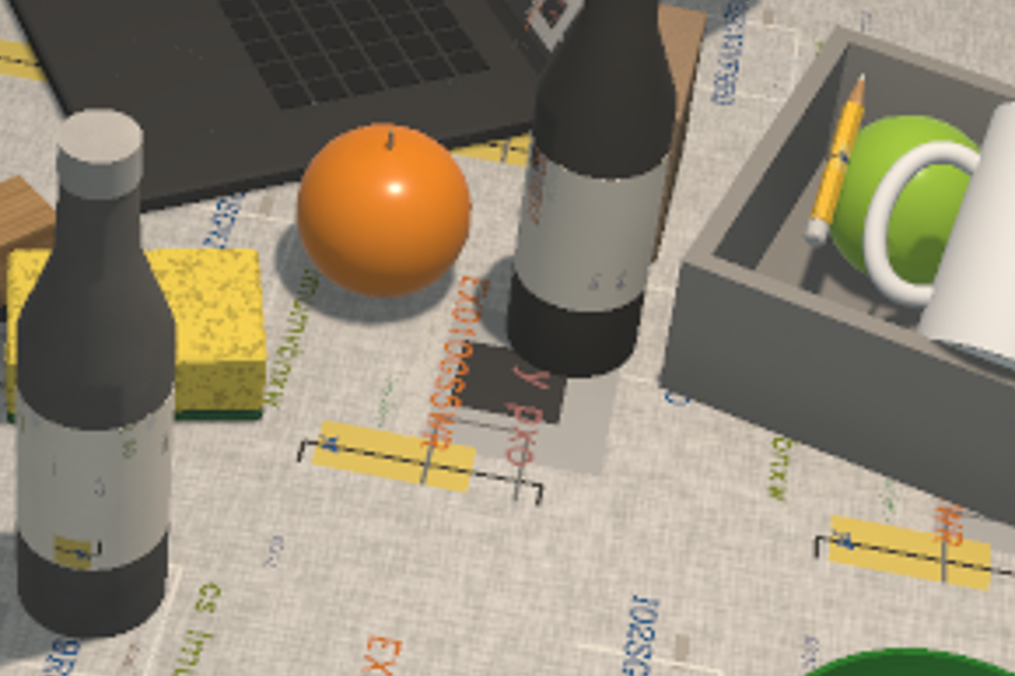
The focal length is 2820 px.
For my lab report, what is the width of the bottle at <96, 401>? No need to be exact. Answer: 6 centimetres
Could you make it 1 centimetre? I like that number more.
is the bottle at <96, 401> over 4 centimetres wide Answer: yes
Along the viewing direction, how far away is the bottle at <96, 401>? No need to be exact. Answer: 103 centimetres
